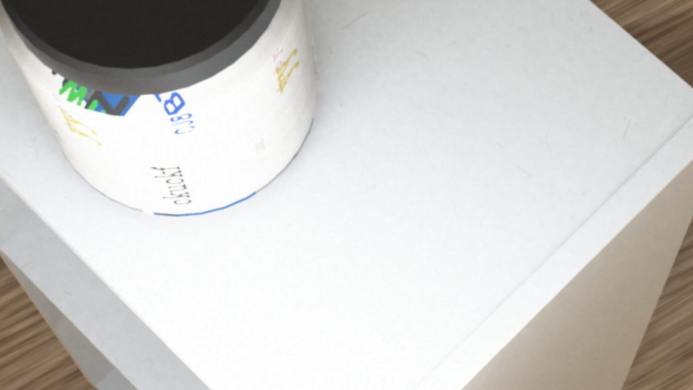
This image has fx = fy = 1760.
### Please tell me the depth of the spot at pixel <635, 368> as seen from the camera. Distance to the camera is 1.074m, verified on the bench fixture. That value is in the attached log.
Using the given value, 1.074m.

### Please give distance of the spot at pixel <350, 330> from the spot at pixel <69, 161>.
I get 0.105m.

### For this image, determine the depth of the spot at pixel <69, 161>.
The camera is 0.56m from the spot at pixel <69, 161>.

